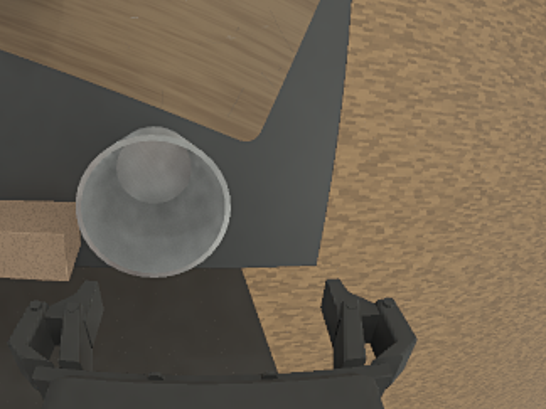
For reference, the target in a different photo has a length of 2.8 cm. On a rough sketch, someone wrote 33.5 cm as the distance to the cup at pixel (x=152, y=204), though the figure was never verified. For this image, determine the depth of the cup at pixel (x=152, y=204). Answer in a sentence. I'd say 29.2 cm.
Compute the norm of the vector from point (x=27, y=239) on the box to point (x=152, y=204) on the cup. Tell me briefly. Approximately 9.4 cm.
